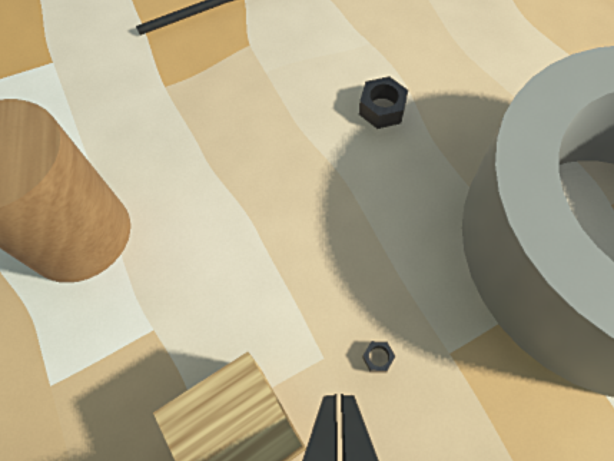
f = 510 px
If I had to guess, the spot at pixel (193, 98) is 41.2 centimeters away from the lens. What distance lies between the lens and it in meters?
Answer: roughly 0.232 m
